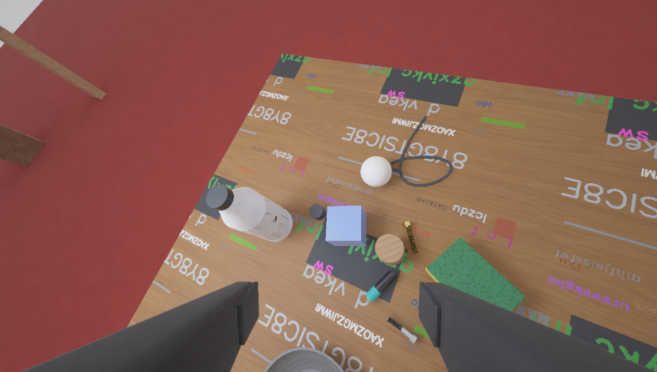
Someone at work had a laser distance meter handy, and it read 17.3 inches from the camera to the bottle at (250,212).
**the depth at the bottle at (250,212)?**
17.3 inches

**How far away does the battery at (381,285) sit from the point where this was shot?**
roughly 18.6 inches

